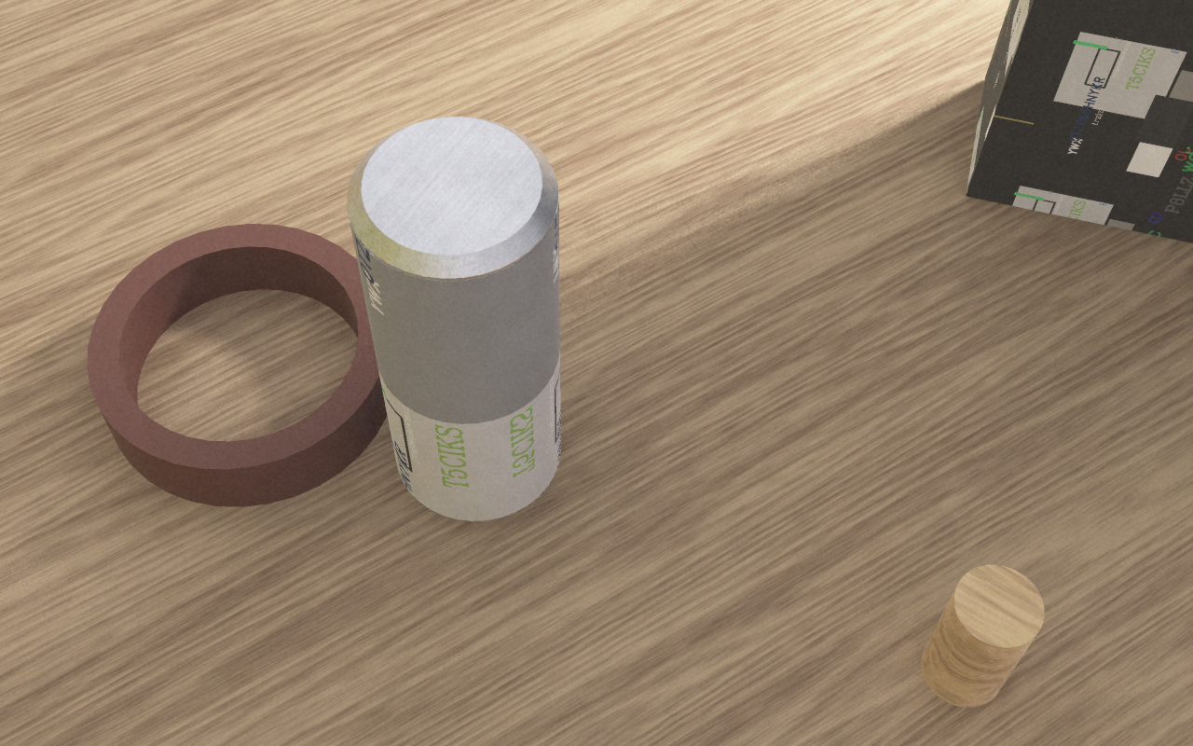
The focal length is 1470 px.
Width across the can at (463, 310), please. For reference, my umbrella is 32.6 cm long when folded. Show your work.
Distance from the camera ≈ 39.1 cm
Edge pixels: (369, 320), (559, 318)
Size in pixels = √((559 − 369)² + (320 − 318)²) = 190 px
Actual size = distance from the camera × size in pixels / focal length = 39.1 × 190 / 1470 = 5.1 cm
